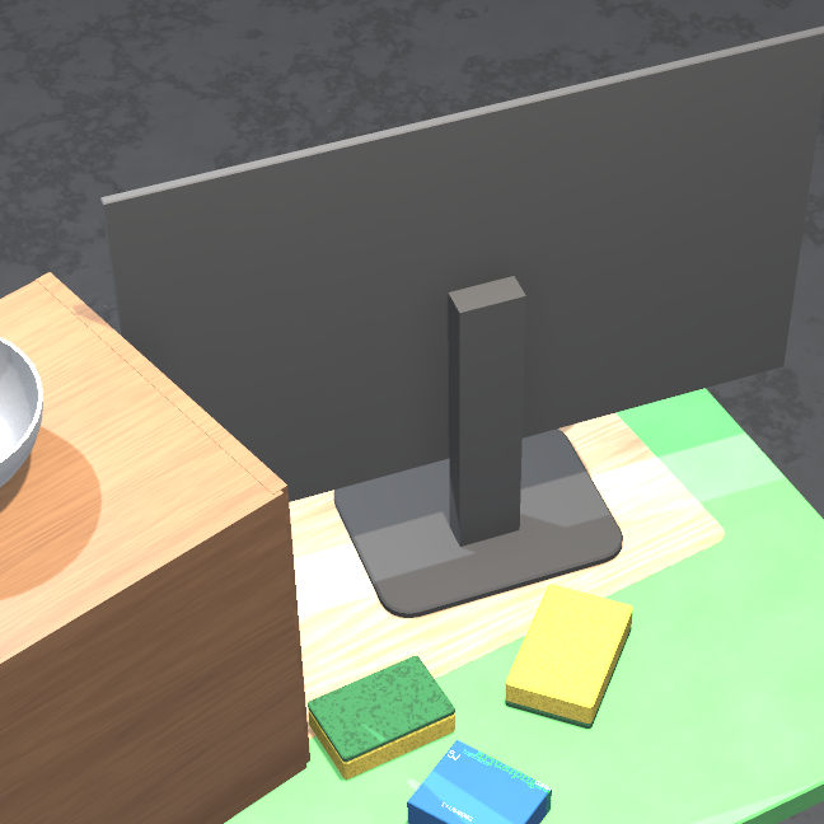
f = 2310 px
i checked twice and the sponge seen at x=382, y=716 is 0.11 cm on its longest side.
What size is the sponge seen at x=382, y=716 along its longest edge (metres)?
0.11 cm can't be right. It looks like about 0.11 meters.
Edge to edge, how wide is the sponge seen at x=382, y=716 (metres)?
0.07 meters
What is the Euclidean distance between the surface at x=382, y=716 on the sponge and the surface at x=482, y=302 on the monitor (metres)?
0.34 meters
